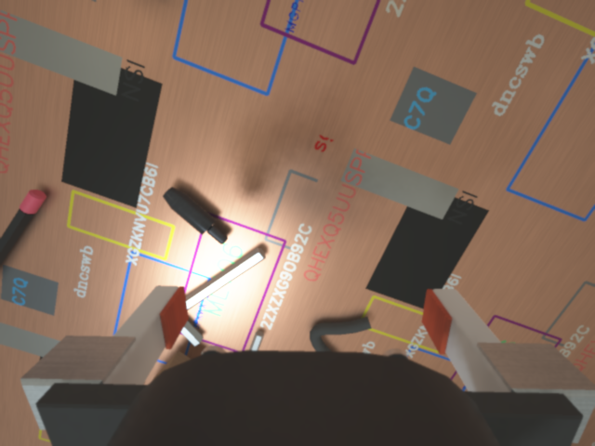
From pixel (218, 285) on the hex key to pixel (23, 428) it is 8 in.
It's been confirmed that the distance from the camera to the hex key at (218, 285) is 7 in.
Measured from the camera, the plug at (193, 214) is 6 in away.
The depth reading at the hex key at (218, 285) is 7 in.
